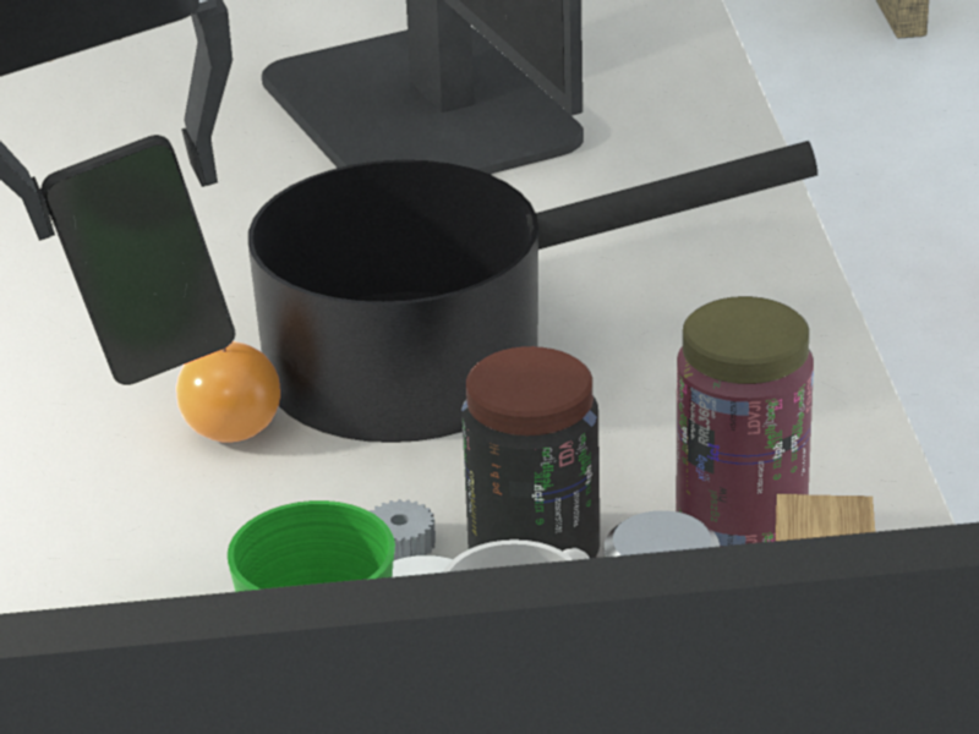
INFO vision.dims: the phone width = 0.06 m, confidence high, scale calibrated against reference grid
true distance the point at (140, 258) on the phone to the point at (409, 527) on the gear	0.19 m
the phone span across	0.06 m
